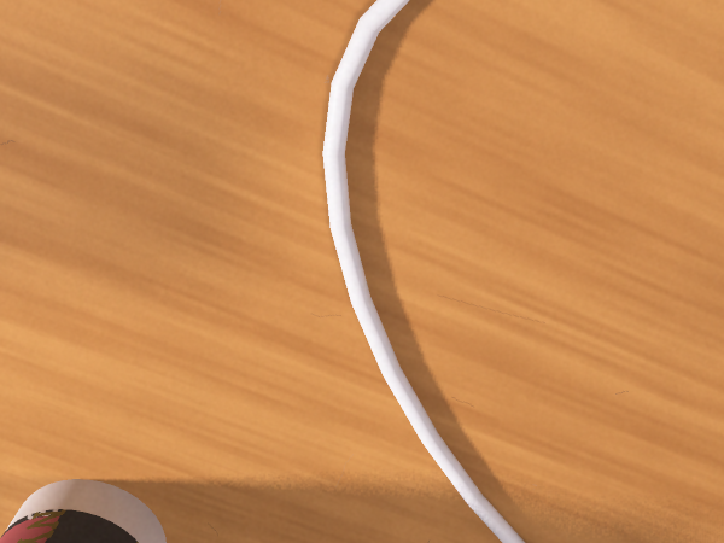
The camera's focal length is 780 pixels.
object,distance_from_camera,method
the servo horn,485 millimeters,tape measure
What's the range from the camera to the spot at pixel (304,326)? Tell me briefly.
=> That's 239 millimeters.
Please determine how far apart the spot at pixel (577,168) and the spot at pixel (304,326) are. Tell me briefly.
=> Around 93 millimeters, point to point.
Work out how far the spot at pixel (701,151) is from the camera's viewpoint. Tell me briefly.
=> Maybe 211 millimeters.
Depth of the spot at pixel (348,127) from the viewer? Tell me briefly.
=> The spot at pixel (348,127) sits about 210 millimeters away.
